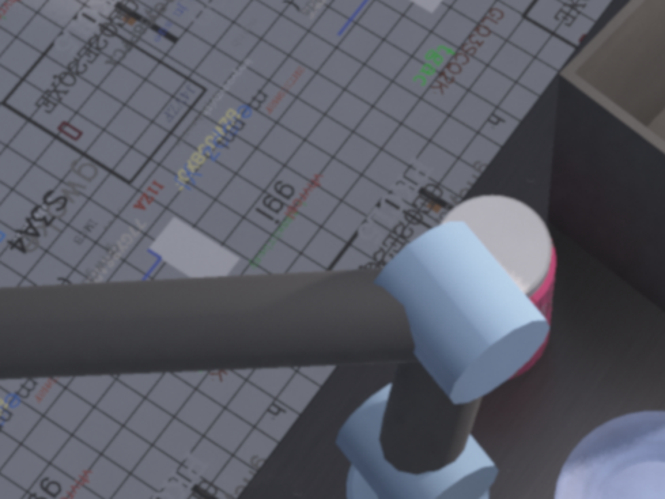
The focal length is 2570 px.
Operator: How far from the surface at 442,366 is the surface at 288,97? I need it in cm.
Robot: Just about 123 cm.
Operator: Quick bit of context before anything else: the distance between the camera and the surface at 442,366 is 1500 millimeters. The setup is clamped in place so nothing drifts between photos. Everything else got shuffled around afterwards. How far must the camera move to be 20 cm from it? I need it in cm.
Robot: It works out to 130 cm.
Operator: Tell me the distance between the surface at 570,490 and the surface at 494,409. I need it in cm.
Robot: Straight line: 9 cm.
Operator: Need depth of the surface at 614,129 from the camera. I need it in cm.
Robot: The depth is 167 cm.
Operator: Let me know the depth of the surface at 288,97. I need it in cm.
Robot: That's 272 cm.
